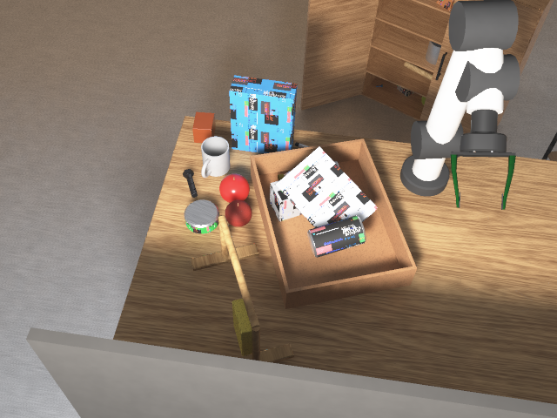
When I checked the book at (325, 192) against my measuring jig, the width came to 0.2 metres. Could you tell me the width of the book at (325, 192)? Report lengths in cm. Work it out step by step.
Actual size = 20.0 cm (as stated)
No estimate is needed, so the answer is 20.0 cm.
